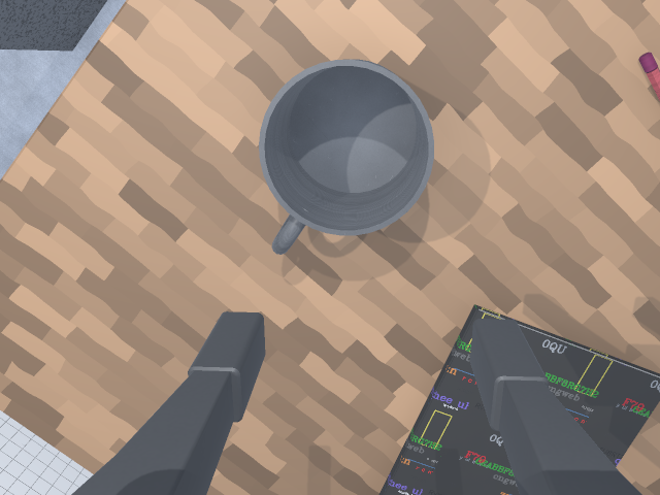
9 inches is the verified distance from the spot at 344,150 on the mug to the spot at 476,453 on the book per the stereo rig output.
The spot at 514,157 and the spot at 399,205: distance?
4 inches
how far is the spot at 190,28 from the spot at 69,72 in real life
35 inches
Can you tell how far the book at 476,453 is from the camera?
15.3 inches
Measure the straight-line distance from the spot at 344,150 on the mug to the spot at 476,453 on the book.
9 inches
